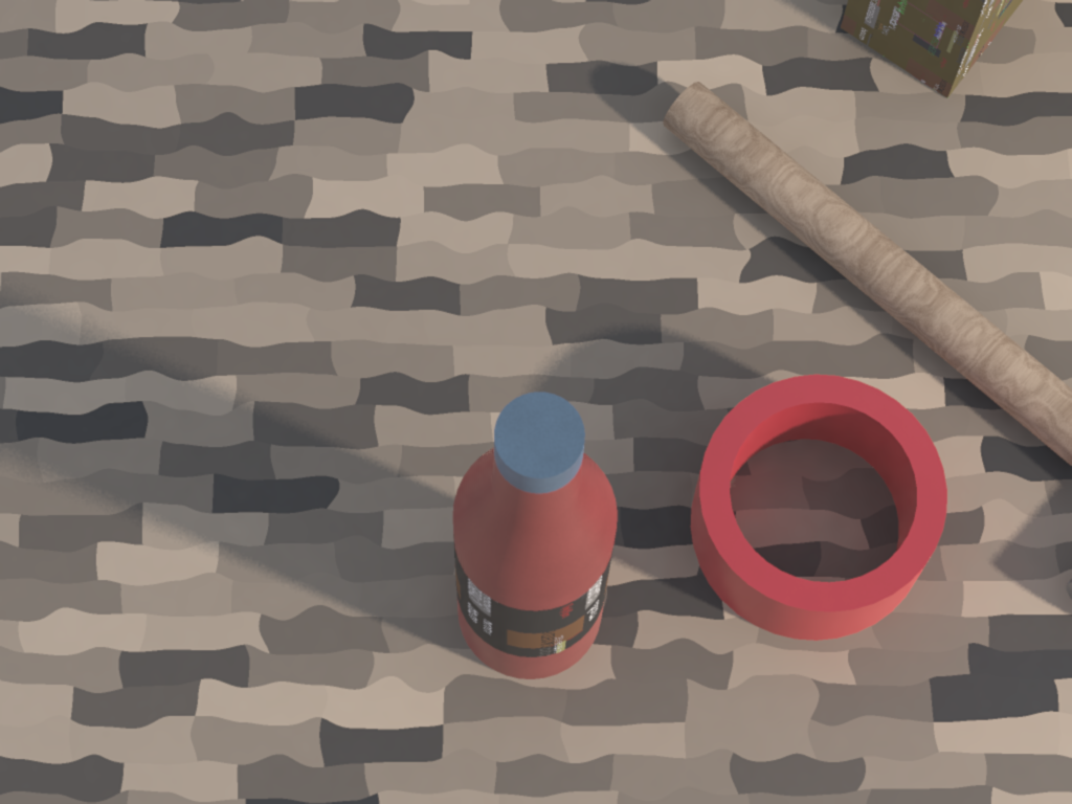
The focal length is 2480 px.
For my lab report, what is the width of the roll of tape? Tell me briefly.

10 cm wide.

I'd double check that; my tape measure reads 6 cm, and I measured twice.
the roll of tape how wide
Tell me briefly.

You said it's 6 cm.

